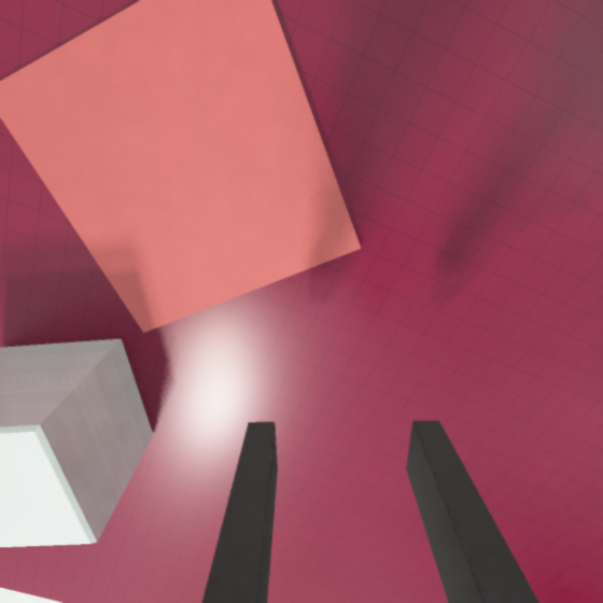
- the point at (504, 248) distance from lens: 0.129 m
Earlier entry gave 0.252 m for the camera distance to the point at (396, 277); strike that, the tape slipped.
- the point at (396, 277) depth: 0.134 m
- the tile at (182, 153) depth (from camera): 0.116 m
